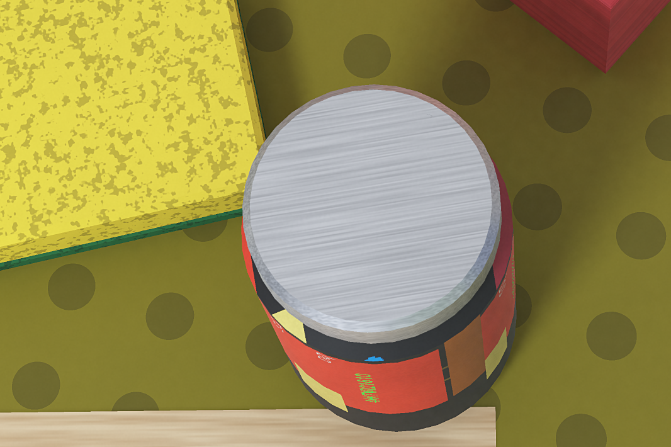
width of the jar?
2.5 inches
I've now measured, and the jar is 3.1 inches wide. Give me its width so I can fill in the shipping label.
3.1 inches
